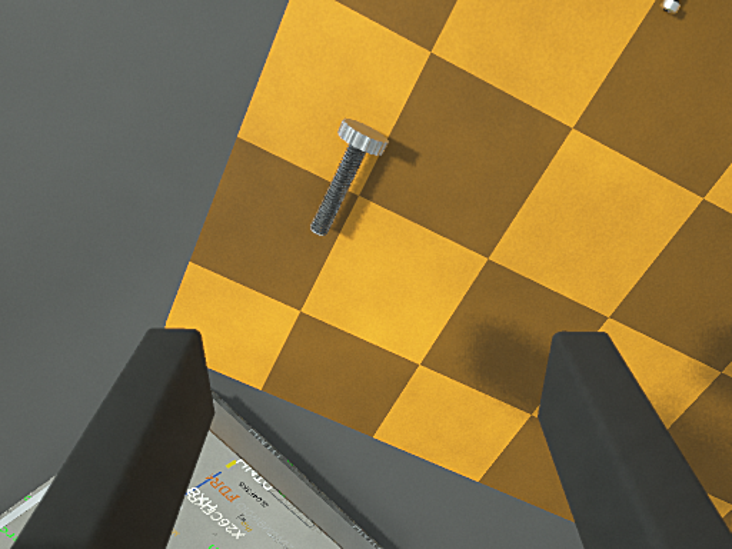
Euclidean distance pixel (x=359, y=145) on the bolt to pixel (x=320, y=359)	83mm
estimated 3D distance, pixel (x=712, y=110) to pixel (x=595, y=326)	74mm
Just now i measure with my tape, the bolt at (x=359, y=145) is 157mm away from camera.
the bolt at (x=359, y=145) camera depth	157mm
